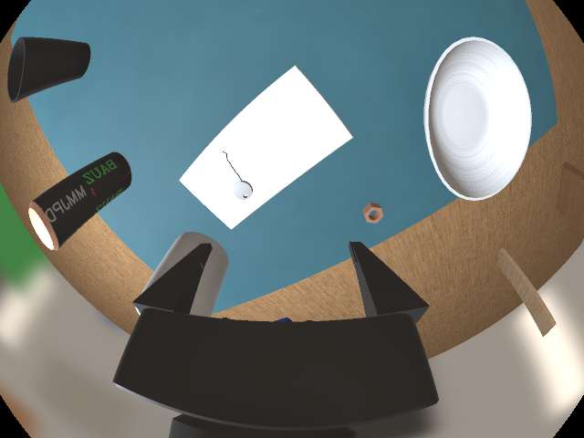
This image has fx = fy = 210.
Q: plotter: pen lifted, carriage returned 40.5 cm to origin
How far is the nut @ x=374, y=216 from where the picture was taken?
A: Roughly 22.2 cm
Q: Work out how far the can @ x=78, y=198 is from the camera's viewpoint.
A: Roughly 12.5 cm
